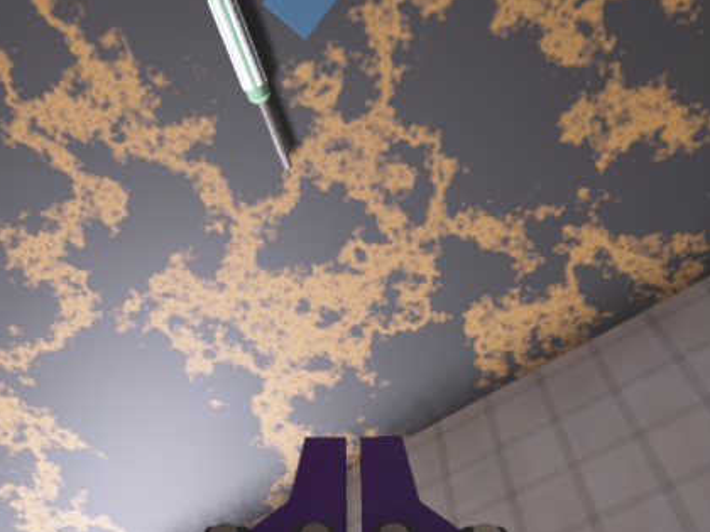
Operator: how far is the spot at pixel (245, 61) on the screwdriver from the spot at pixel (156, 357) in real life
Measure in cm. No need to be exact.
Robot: ~24 centimeters
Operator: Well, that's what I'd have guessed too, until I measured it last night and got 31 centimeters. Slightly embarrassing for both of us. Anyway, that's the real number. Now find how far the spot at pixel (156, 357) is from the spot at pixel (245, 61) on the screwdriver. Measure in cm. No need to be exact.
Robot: I get 31 centimeters.
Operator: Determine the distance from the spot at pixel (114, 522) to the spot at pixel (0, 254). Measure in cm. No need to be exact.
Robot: It comes to 35 centimeters.
